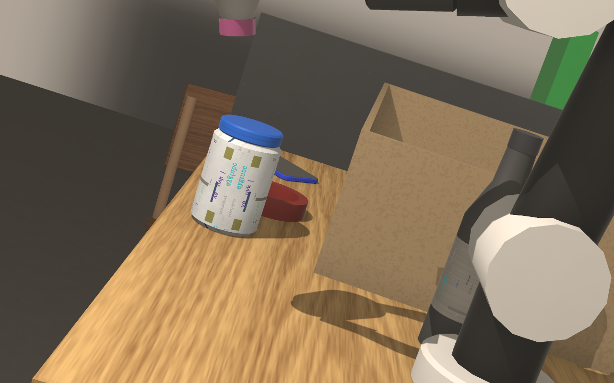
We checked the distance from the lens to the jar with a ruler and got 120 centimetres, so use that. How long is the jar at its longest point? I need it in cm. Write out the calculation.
Depth = 120.0 cm, as given
Endpoints: (220, 232), (254, 120)
Size in pixels = sqrt((254 - 220)^2 + (232 - 120)^2) = 117 px
Focal length ≈ 900 px
True size = depth * size in pixels / focal length = 120.0 * 117 / 900 = 15.6 cm
